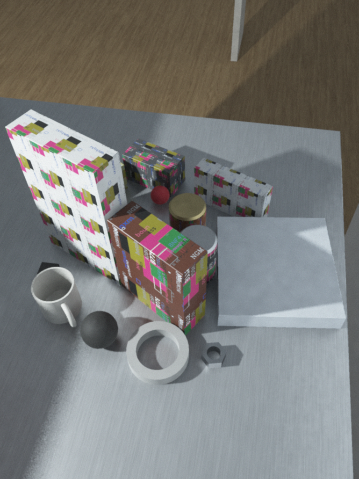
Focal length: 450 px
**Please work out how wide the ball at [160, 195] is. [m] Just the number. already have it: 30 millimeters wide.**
0.03

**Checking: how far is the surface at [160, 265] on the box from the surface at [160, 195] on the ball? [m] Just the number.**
0.241

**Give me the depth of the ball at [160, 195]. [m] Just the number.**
0.739

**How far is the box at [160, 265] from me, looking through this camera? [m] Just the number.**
0.522

